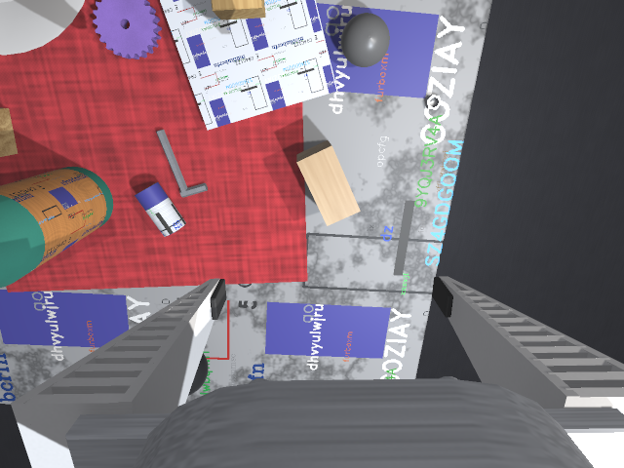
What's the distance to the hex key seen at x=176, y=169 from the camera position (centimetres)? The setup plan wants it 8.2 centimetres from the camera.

37.7

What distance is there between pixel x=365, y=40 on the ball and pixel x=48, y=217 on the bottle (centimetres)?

29.1

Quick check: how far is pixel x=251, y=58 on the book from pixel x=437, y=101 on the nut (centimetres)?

18.3

